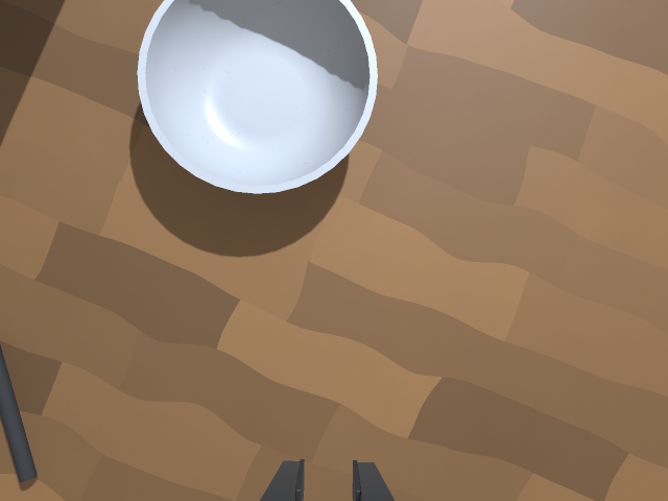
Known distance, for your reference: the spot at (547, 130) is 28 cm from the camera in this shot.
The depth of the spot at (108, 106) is 27.3 cm.
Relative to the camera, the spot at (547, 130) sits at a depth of 28 cm.
